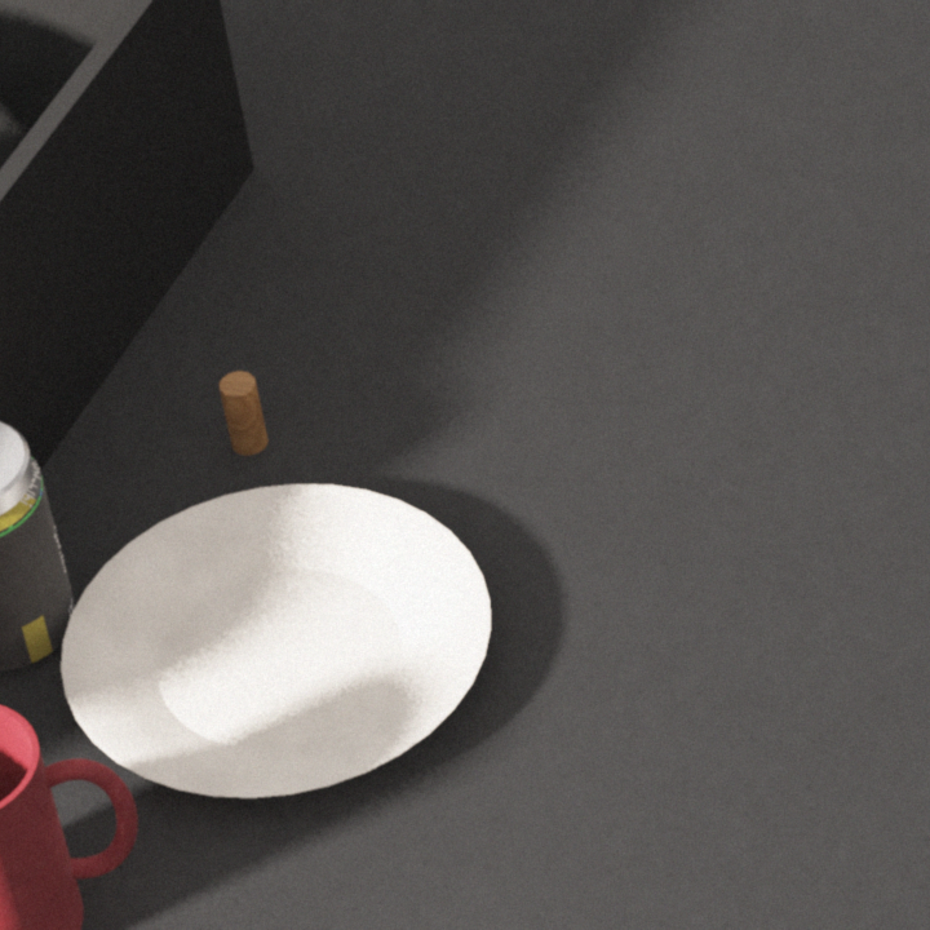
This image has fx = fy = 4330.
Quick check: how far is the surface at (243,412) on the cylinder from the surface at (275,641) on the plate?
15 cm
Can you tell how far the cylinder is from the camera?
228 cm
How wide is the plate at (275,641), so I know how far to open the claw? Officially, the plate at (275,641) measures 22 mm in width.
About 22 cm, going by the photo. Is 22 mm a typo?
